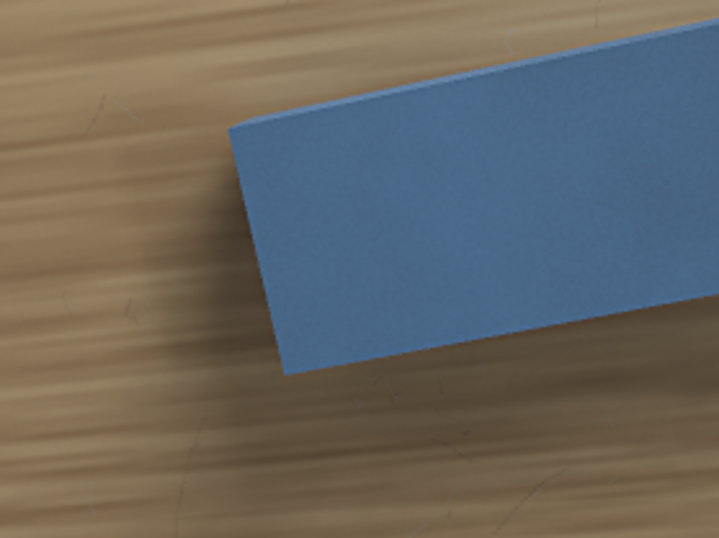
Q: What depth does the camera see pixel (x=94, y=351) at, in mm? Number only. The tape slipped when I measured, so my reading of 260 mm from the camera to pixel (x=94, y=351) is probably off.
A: 232
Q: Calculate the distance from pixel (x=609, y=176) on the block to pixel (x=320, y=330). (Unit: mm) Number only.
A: 51
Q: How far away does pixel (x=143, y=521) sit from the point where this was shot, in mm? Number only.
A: 237
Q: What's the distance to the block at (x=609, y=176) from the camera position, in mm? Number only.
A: 196
